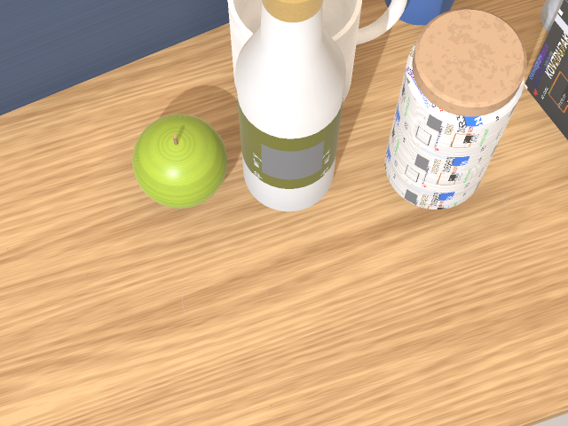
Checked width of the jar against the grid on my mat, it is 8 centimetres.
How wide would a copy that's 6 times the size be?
That would be 48 centimetres.
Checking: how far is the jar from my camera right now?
In camera coordinates, the jar has a depth of 71.3 centimetres.
